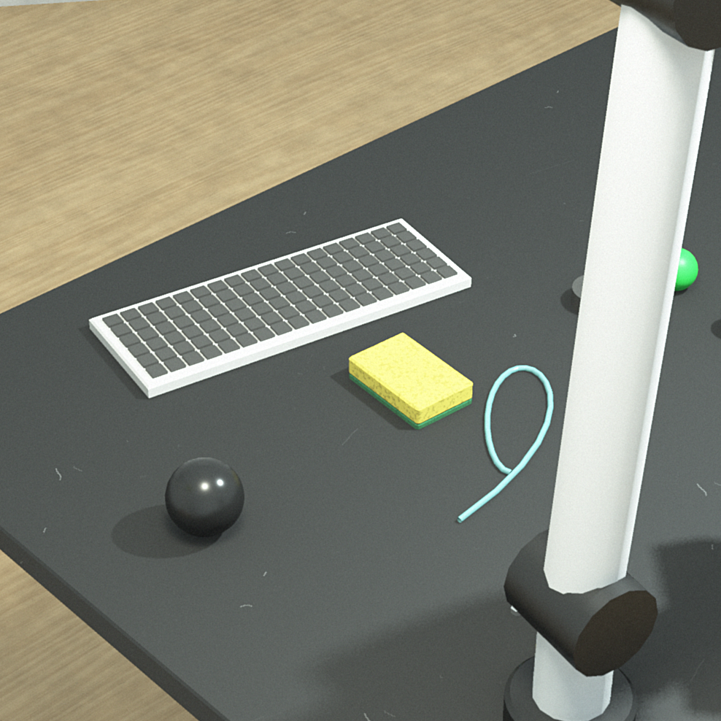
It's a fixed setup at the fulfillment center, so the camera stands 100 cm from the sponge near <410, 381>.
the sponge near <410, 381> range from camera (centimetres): 100
